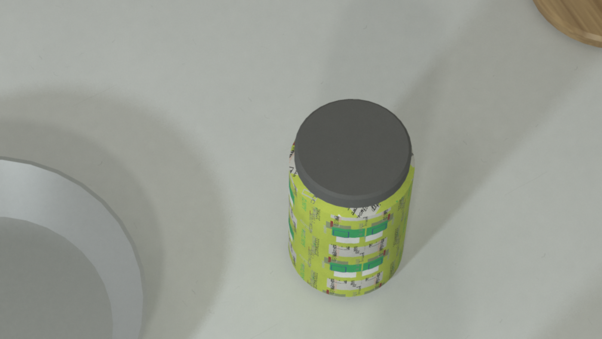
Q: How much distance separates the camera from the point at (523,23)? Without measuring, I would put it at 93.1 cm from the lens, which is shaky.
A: 125.9 cm
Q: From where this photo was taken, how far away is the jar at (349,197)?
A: 101.5 cm
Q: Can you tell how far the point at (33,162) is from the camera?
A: 113.8 cm
